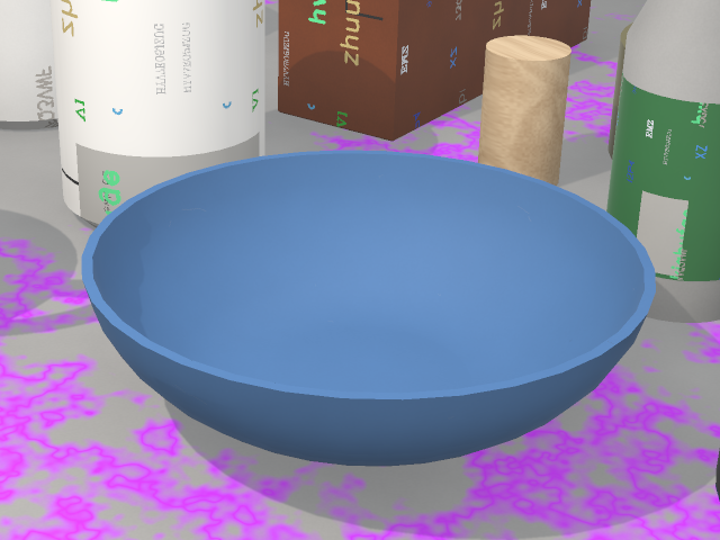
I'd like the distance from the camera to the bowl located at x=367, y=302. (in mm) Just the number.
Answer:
454
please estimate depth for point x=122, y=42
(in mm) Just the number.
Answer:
468
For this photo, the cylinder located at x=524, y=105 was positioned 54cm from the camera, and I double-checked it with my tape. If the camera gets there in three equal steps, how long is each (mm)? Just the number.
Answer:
180
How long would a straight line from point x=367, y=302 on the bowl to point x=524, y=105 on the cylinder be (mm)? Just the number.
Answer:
126
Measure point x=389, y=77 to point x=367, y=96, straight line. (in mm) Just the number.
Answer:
15
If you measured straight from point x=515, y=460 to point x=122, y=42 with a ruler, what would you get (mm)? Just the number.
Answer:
195
